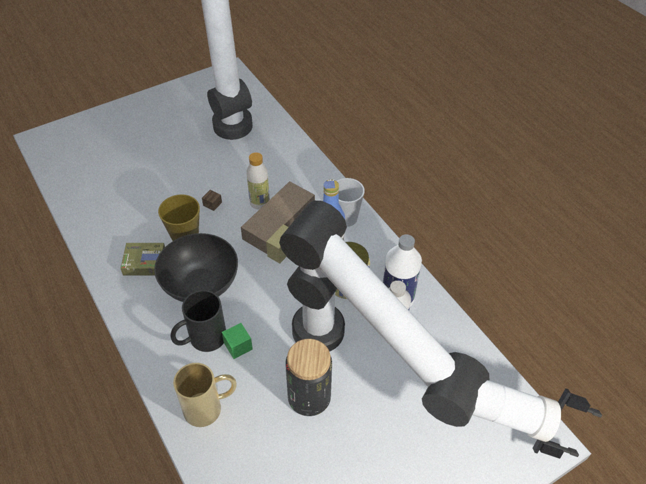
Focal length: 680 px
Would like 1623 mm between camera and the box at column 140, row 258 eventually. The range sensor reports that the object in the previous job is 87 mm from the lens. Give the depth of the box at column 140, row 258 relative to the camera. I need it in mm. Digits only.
1467
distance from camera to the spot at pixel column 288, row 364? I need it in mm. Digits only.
1167
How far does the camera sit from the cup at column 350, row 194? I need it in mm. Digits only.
1560
